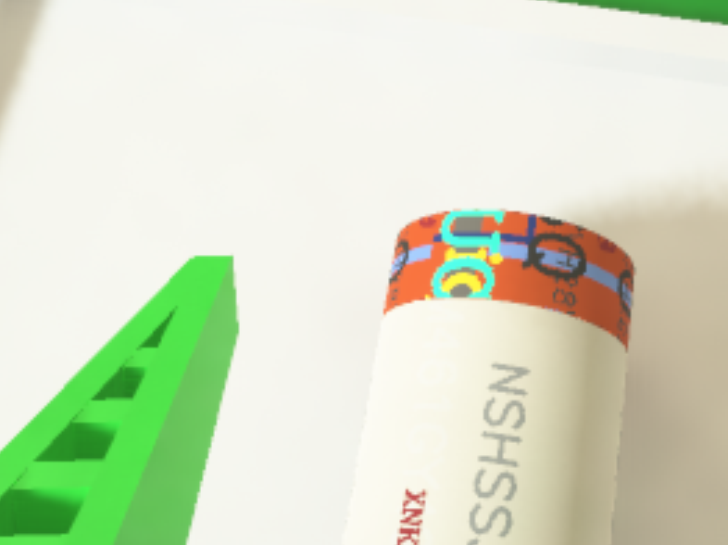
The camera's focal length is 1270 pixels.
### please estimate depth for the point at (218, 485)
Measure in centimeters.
about 18.5 centimeters

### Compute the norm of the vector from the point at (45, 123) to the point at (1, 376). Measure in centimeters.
about 4.1 centimeters

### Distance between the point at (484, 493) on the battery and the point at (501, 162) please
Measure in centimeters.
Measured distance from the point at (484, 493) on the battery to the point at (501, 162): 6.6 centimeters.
6.6 centimeters

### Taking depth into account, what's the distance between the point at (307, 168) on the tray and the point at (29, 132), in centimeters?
about 4.5 centimeters

